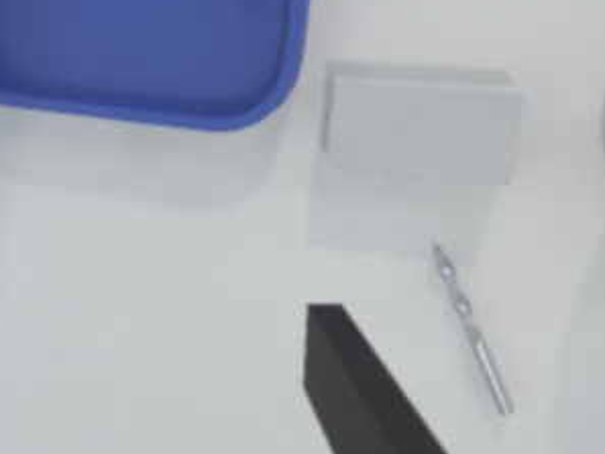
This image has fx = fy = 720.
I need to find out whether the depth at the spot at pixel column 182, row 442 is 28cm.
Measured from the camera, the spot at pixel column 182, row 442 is 33.7cm away.
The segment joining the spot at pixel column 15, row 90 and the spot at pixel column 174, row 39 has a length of 7.5cm.
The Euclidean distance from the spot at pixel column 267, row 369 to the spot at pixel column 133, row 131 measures 11.8cm.
